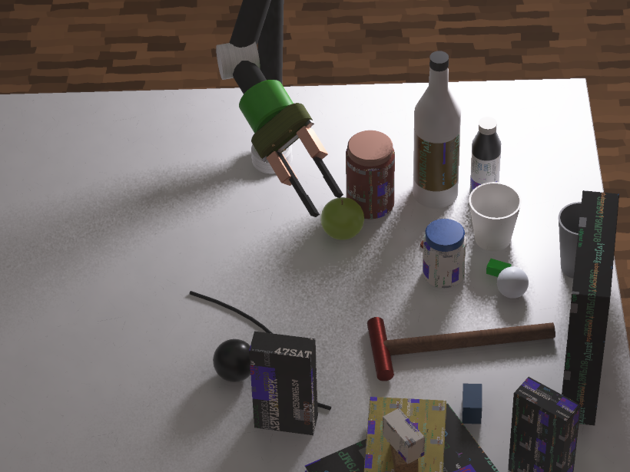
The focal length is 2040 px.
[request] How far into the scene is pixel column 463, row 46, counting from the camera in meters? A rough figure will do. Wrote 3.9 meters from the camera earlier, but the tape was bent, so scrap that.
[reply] Looks like 4.8 meters.
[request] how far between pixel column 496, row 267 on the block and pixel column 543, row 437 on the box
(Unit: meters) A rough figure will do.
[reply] ~0.4 meters
